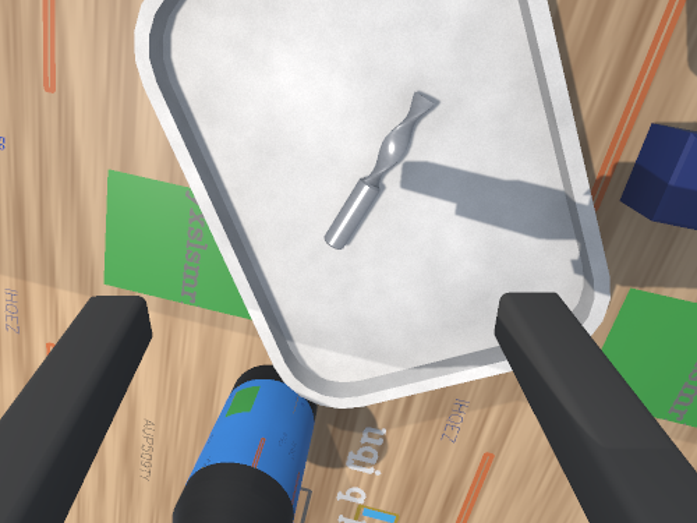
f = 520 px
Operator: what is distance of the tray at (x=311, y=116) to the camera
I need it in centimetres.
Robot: 24 cm
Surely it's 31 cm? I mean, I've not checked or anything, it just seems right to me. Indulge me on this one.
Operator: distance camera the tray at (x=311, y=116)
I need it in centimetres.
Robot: 24 cm
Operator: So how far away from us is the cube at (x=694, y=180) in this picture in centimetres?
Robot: 21 cm
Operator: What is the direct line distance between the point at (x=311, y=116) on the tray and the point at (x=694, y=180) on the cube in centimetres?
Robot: 16 cm
